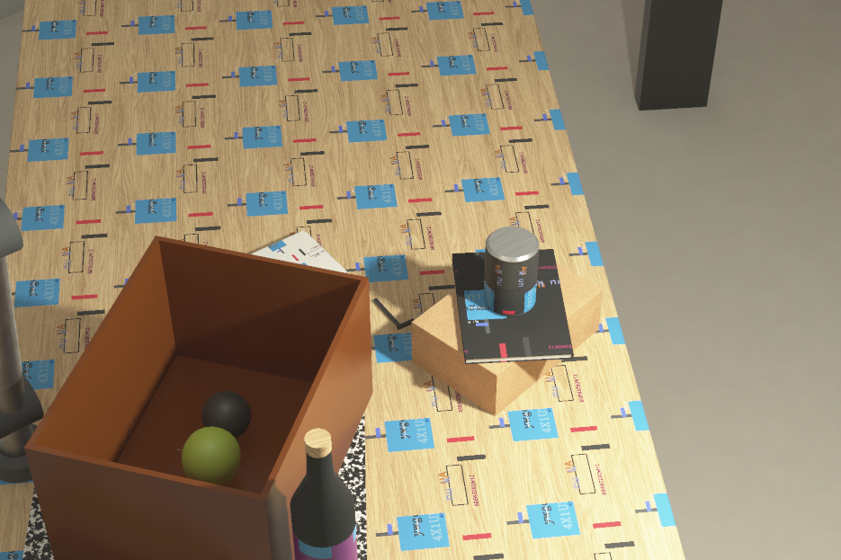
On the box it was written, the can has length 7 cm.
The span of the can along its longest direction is 7 cm.
